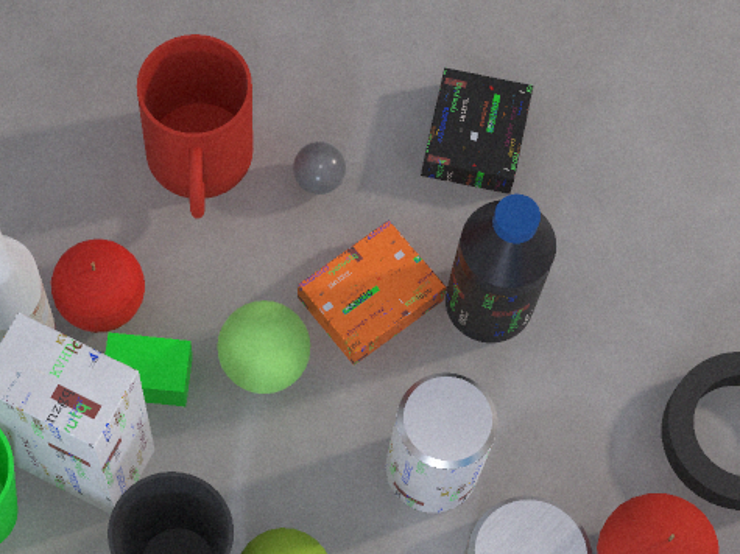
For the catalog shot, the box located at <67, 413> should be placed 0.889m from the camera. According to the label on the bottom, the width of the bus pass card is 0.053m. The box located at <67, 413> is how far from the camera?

1.103m

